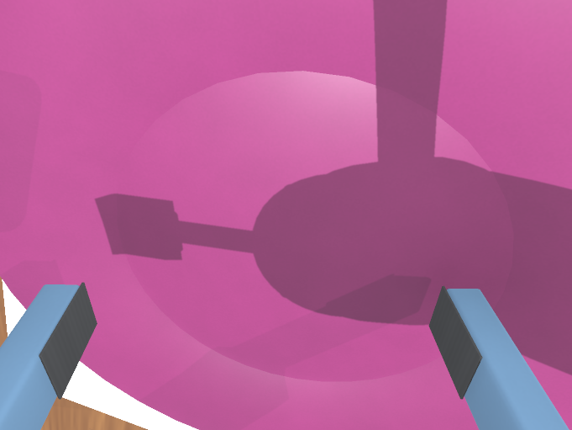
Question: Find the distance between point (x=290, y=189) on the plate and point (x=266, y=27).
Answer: 48 millimeters

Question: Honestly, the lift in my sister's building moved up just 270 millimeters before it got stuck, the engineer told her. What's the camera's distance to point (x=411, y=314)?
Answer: 147 millimeters

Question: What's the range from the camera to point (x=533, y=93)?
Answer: 92 millimeters

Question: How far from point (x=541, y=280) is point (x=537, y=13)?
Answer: 82 millimeters

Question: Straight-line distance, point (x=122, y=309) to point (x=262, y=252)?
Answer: 73 millimeters

